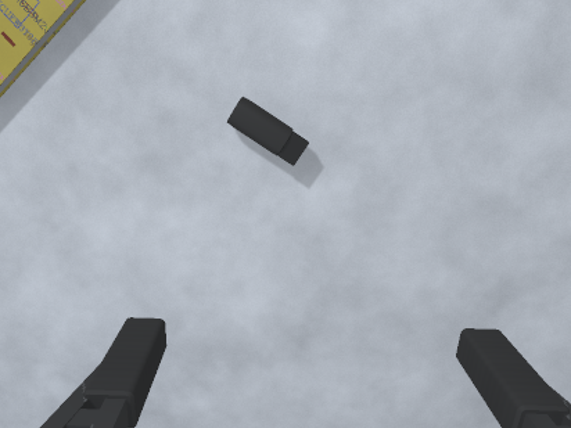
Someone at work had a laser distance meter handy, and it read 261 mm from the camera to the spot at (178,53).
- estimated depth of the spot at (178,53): 261 mm
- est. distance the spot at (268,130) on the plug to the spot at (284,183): 42 mm
